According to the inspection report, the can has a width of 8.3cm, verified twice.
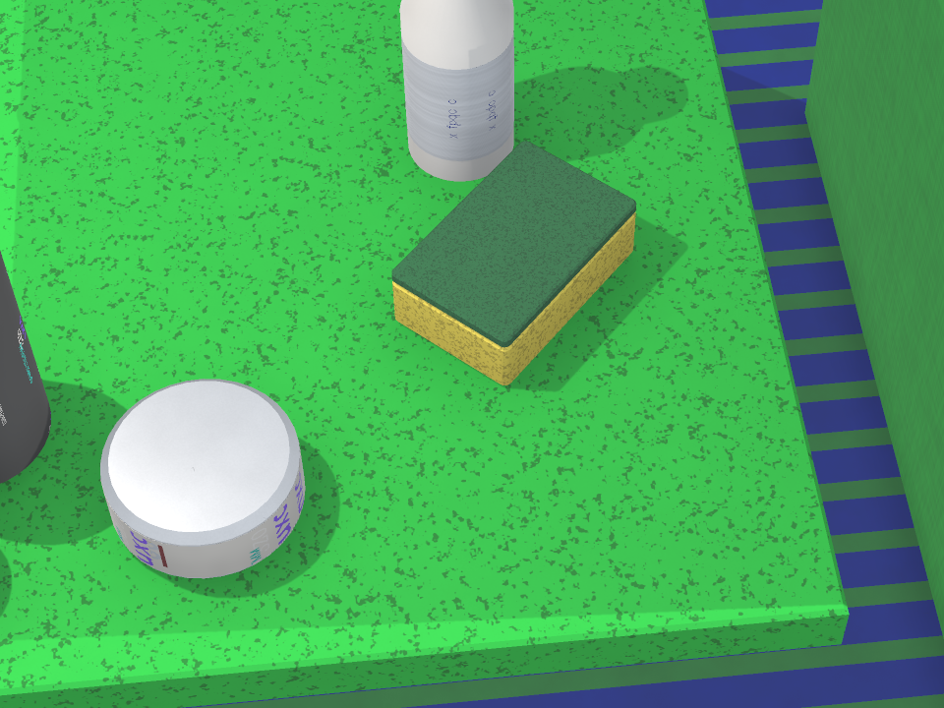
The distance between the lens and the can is 86.5cm.
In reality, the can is 8.3cm wide.
